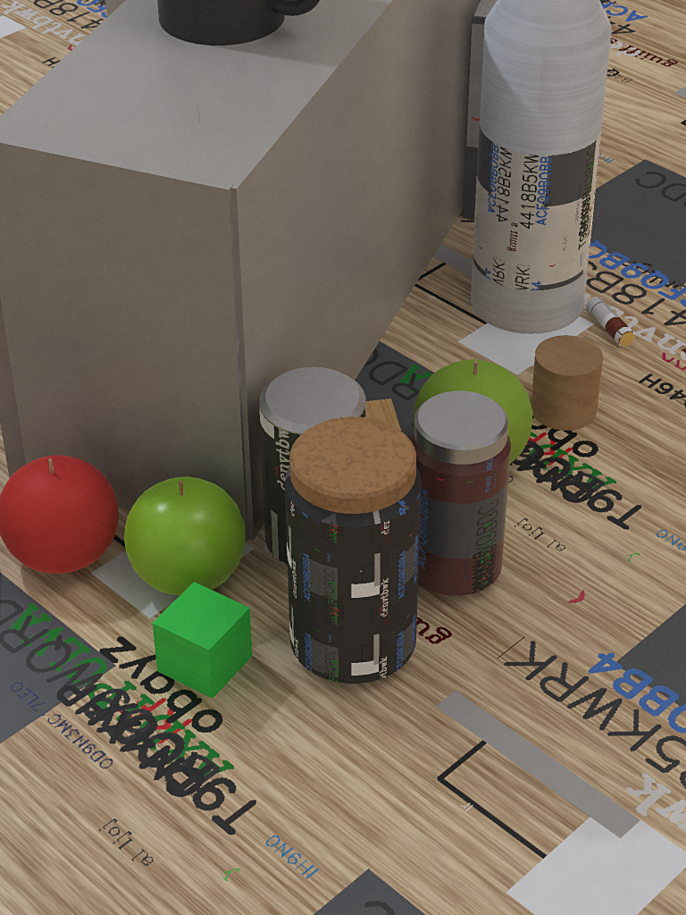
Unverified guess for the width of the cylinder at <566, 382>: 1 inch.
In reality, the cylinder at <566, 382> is 2 inches wide.
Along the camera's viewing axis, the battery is 53 inches out.
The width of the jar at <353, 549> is 3 inches.
